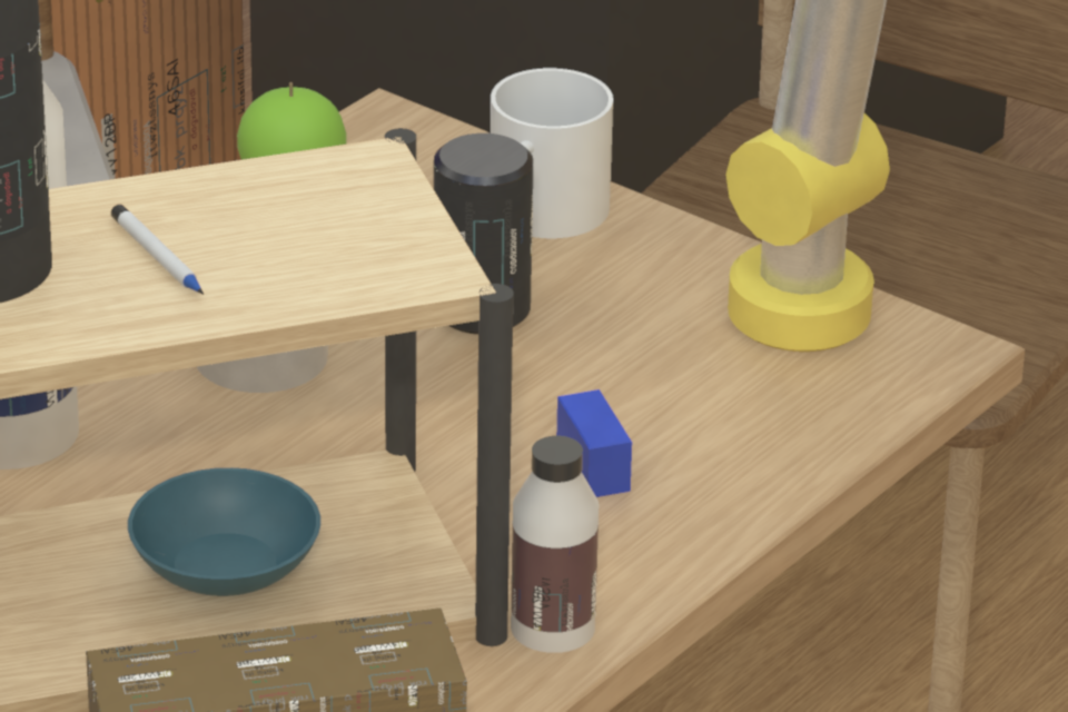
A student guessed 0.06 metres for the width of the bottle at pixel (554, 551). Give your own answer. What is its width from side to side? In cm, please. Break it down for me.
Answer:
Distance from the camera ≈ 245.1 cm
Edges: (512, 543), (596, 545)
Span in the image = sqrt((596 - 512)^2 + (545 - 543)^2) = 84 px
Focal length ≈ 4150 px
Real span = distance from the camera * span in the image / focal length = 245.1 * 84 / 4150 = 5.0 cm
